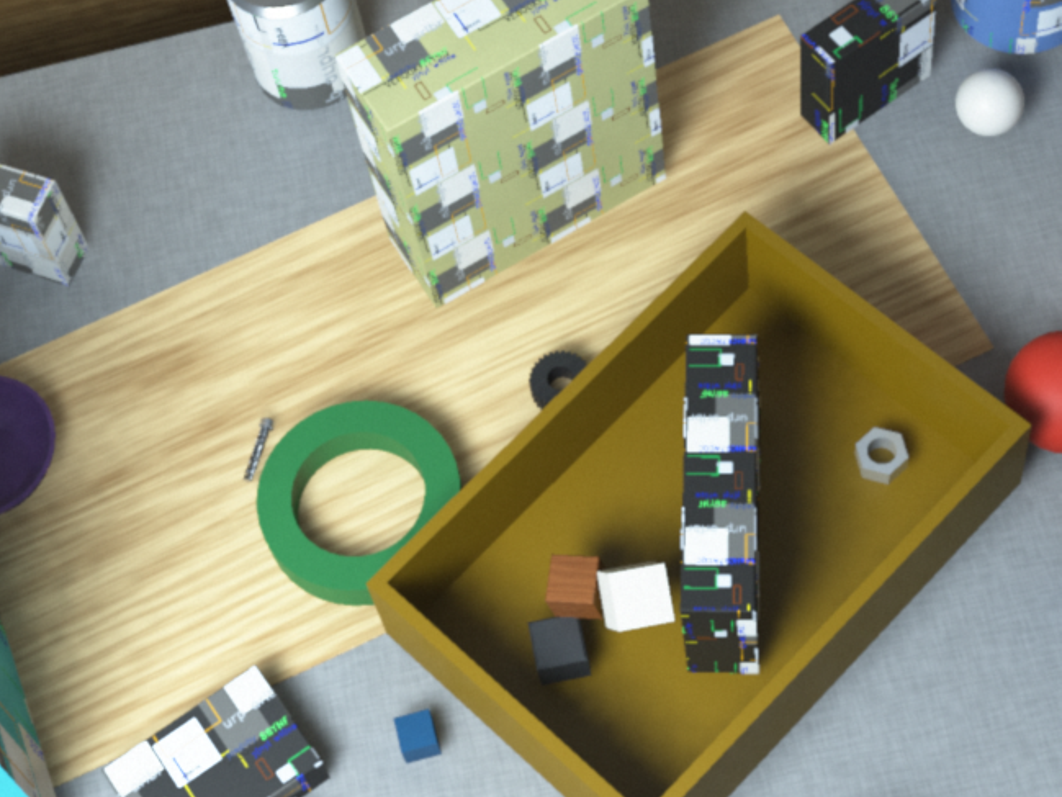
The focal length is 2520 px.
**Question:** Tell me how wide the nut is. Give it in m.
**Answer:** approximately 0.03 m

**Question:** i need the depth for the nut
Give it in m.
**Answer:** approximately 1.4 m

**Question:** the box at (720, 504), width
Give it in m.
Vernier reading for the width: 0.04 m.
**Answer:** 0.04 m

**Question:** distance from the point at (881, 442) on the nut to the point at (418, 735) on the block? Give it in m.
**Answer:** approximately 0.31 m

